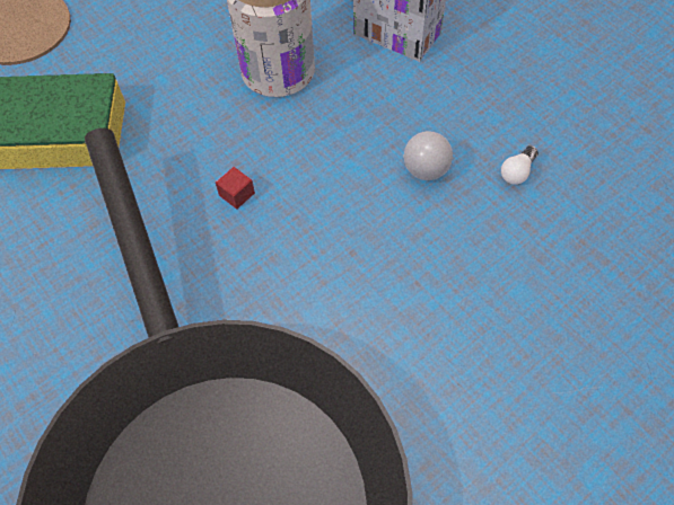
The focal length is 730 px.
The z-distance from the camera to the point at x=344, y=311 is 550 mm.
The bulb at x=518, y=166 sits 586 mm from the camera.
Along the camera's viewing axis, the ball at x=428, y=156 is 577 mm out.
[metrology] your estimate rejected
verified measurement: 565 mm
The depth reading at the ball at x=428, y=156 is 565 mm.
